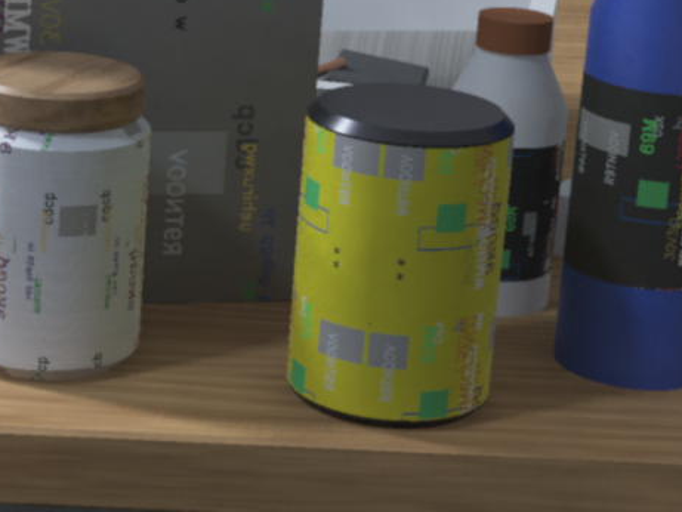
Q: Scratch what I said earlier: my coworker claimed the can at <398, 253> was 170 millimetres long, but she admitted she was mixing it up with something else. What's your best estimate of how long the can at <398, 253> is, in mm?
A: 126 millimetres
